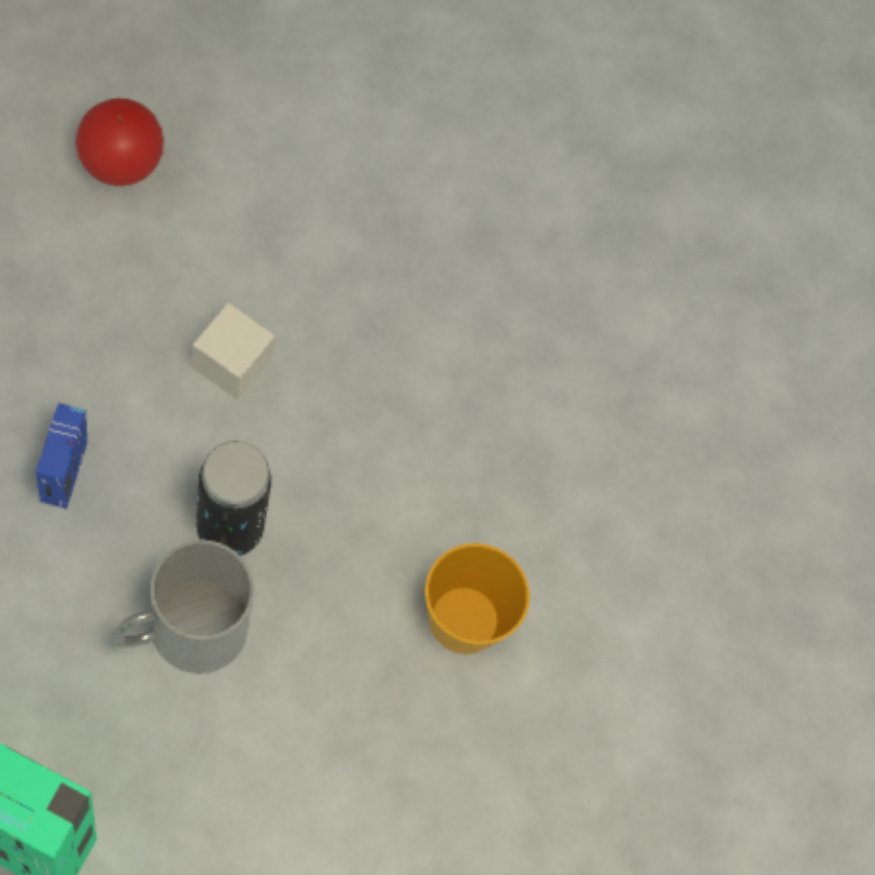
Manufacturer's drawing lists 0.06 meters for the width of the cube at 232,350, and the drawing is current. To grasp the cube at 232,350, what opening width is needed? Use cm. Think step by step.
Physical span: about 6.0 cm, as given
There's nothing to calculate: the width is 6.0 cm.
